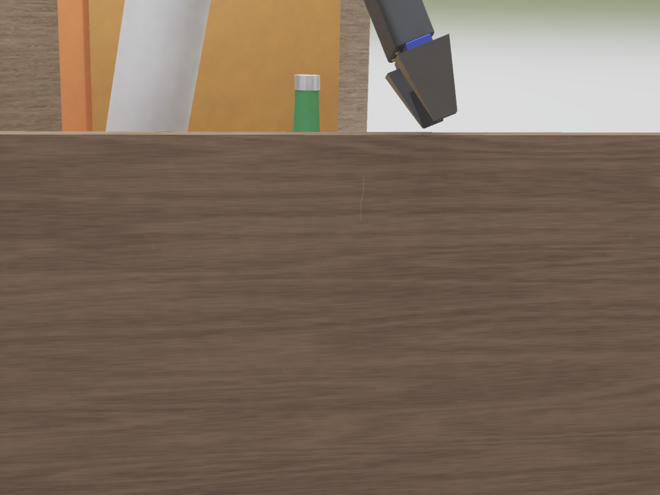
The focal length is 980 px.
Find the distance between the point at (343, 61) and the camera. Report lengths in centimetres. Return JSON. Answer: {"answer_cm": 633.7}
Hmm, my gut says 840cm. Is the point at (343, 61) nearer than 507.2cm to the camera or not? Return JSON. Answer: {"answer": false}
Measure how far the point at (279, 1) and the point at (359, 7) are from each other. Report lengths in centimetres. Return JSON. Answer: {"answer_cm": 394.8}
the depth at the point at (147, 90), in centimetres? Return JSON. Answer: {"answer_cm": 80.4}
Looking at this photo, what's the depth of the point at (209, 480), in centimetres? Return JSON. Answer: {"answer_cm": 71.5}
